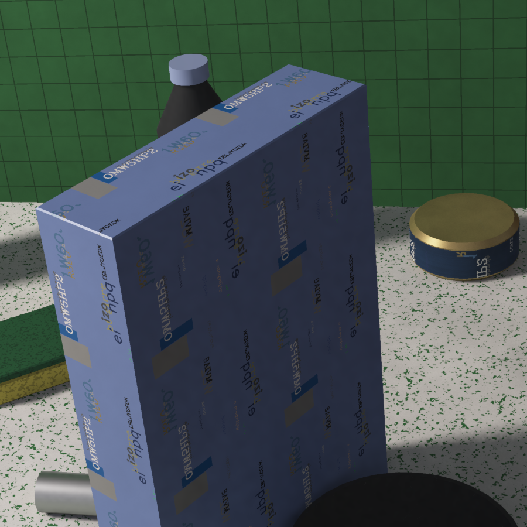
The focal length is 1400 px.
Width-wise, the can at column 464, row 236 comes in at 8.3 centimeters.
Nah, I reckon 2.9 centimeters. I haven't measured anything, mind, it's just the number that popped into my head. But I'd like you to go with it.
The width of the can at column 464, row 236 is 8.3 centimeters.
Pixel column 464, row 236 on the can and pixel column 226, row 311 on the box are 40.8 centimeters apart.
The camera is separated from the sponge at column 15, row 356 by 102.6 centimeters.
